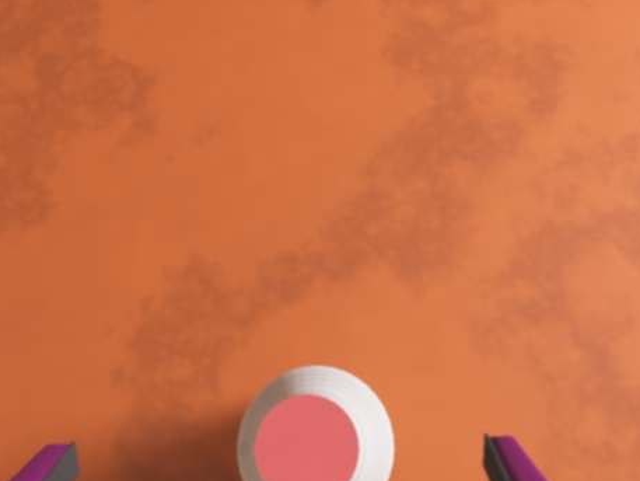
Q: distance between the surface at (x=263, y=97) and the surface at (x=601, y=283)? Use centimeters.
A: 20.8 centimetres
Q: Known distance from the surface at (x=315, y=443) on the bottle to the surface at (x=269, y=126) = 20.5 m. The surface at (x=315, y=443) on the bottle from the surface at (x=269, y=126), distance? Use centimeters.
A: I think there's been a mix-up: it looks like 20.5 centimetres, not 20.5 m.
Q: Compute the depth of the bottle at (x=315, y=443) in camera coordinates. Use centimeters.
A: 16.4 centimetres
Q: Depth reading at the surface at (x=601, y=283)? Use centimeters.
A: 28.7 centimetres
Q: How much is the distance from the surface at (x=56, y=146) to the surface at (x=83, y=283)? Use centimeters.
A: 8.5 centimetres
